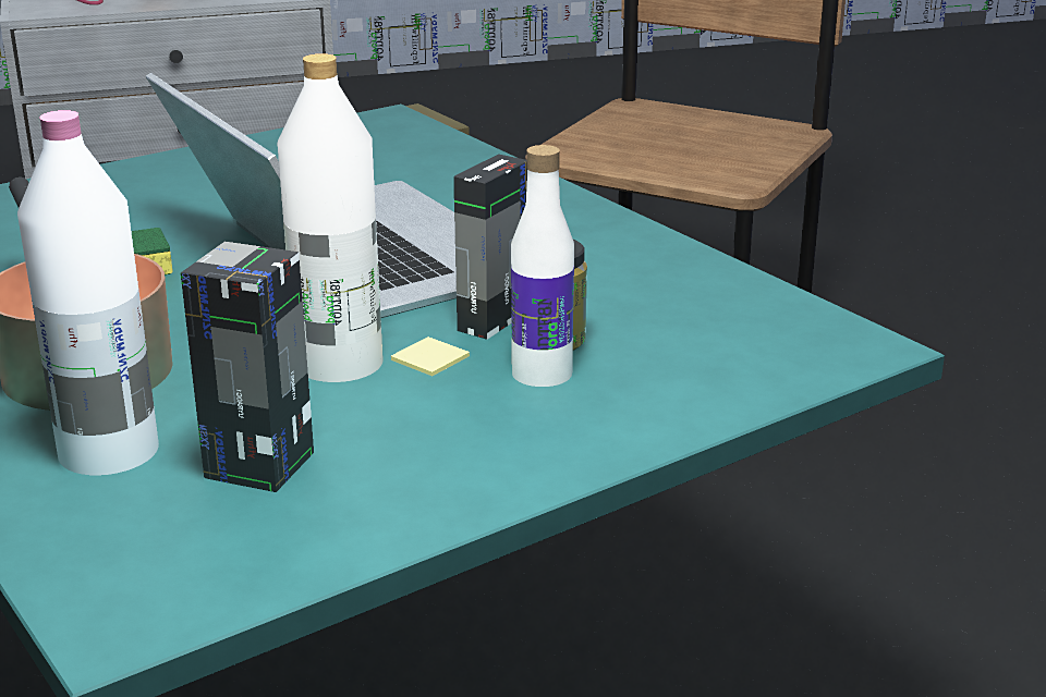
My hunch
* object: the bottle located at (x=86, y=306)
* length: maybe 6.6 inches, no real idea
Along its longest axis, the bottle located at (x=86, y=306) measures 12.5 inches.
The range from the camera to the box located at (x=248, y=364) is 47 inches.
